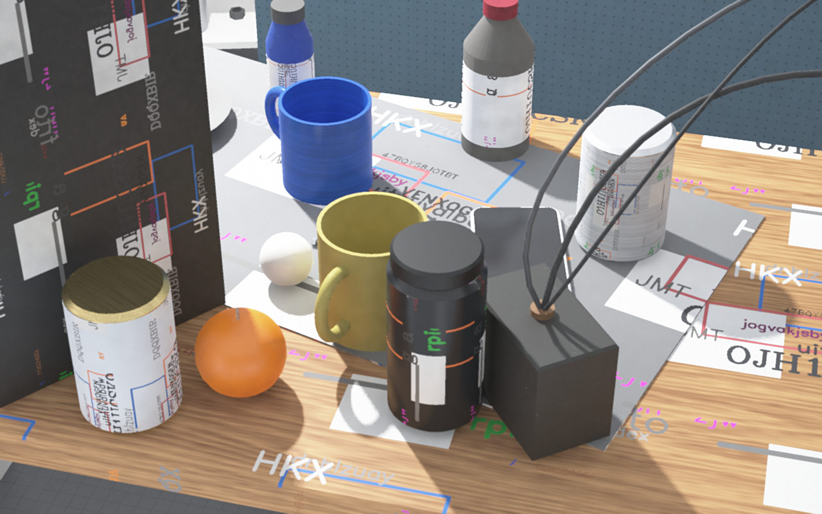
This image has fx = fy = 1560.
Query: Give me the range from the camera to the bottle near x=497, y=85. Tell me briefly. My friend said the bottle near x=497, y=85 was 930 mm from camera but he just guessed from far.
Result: It's about 1345 mm away.
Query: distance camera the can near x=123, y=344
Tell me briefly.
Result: That's 1058 mm.
